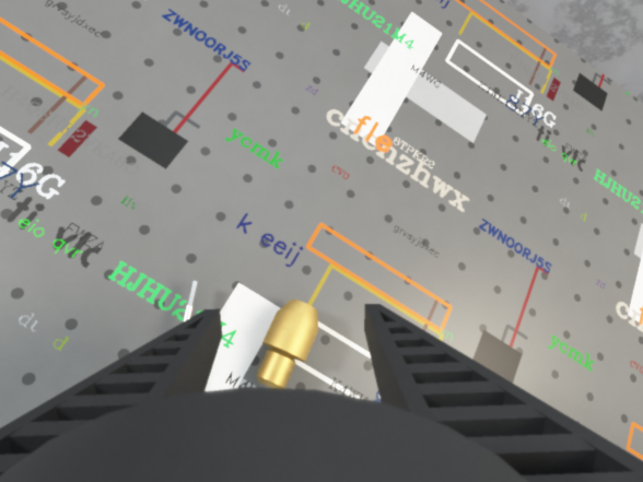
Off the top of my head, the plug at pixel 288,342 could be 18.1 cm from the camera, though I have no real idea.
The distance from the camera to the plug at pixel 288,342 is 15.7 cm.
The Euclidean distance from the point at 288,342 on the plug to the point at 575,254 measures 17.4 cm.
